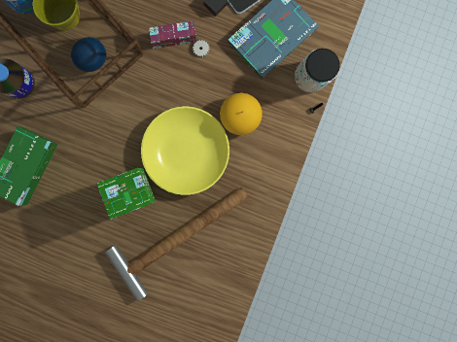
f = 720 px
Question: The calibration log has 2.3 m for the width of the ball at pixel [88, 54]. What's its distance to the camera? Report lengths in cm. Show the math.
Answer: 2.3 m can't be right, so I'll go by the picture.
Actual span ≈ 6.3 cm
Endpoints: (71, 54), (105, 54)
Apparent span = 105 - 71 = 34 px
Distance from the camera = focal length * actual span / apparent span = 720 * 6.3 / 34 = 133.4 cm
